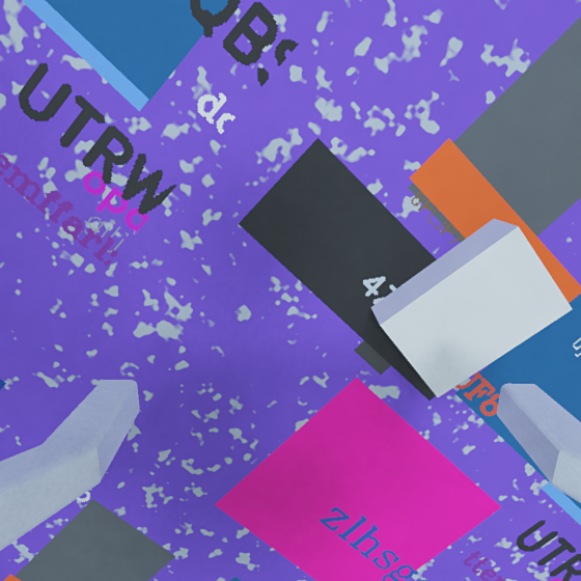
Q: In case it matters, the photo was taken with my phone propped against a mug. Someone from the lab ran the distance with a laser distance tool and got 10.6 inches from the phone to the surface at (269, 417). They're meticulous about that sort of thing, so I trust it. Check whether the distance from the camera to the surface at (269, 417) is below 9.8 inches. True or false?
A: False.
